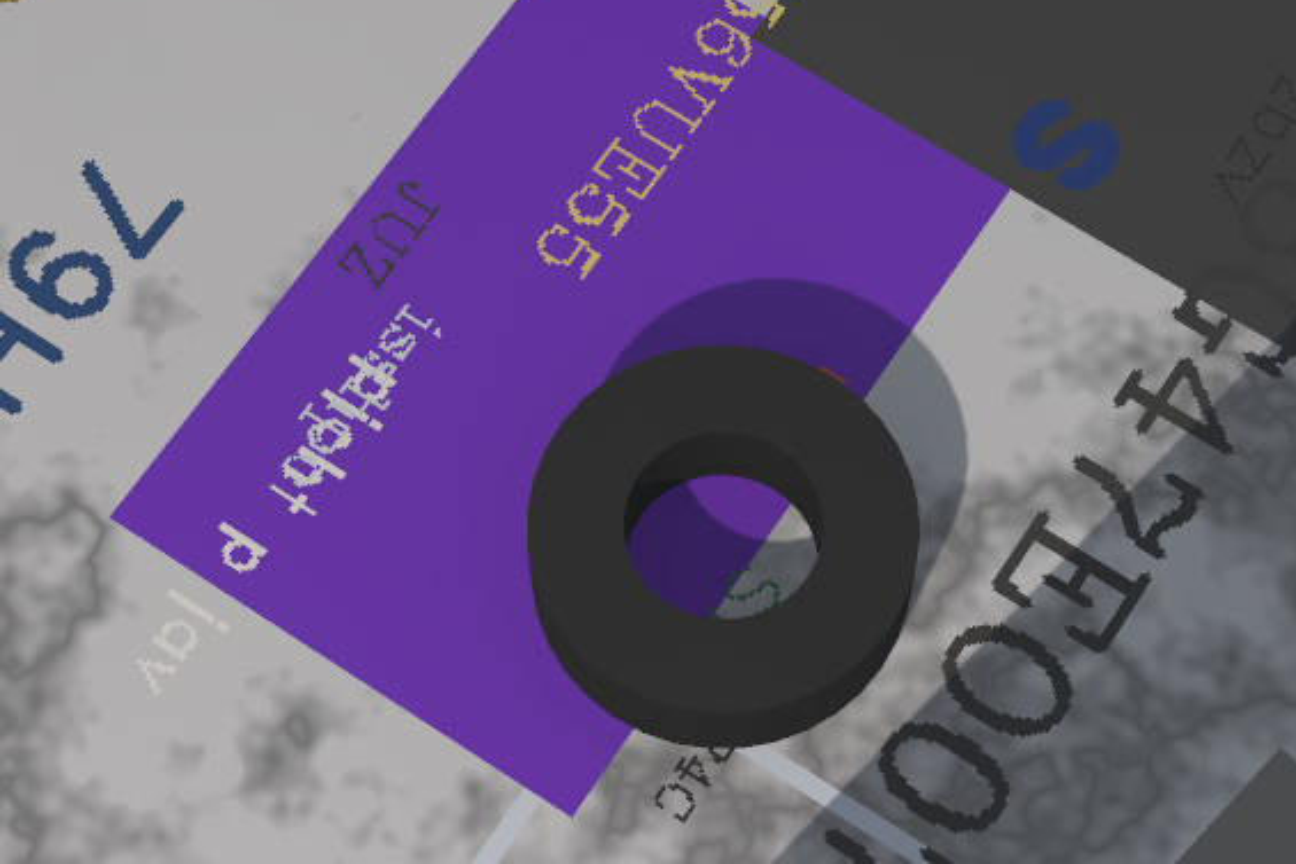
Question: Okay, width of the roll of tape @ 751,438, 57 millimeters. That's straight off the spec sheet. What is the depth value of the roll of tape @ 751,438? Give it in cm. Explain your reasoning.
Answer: Actual size ≈ 5.7 cm (your figure)
Edge pixels: (528, 547), (916, 547)
Size in pixels = 916 - 528 = 388 px
Focal length ≈ 3460 px
Distance from the camera = focal length · actual size / size in pixels = 3460 · 5.7 / 388 = 50.8 cm
